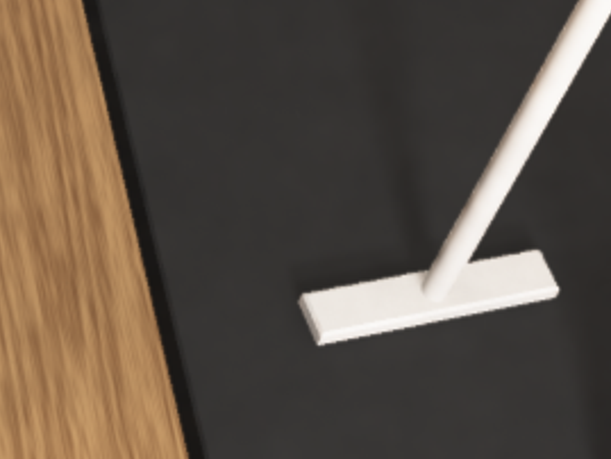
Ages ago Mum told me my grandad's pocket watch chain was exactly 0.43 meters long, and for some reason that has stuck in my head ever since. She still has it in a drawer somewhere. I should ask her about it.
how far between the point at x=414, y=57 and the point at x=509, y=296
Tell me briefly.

~0.19 meters

